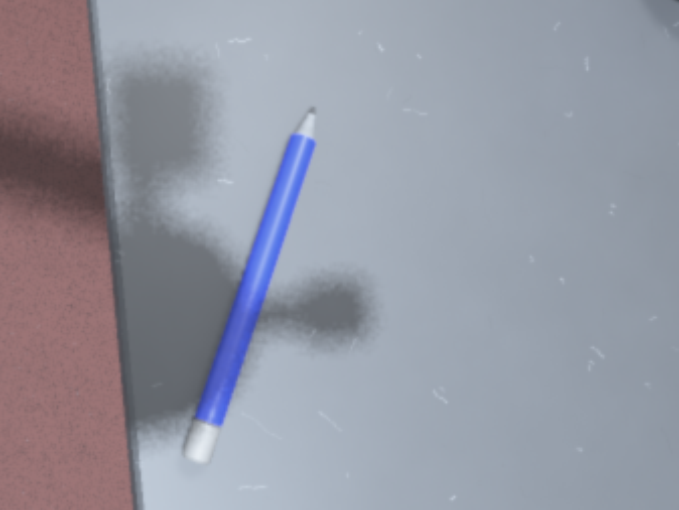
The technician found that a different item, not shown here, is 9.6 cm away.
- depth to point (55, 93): 121.3 cm.
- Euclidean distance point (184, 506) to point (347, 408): 7.1 cm.
